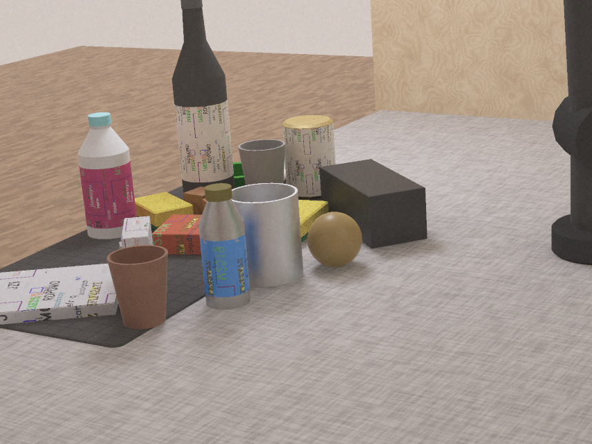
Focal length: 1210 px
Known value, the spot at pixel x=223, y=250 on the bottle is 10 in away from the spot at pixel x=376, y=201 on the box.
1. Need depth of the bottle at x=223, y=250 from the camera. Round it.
53 in
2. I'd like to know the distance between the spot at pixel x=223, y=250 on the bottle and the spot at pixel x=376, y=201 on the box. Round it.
10 in
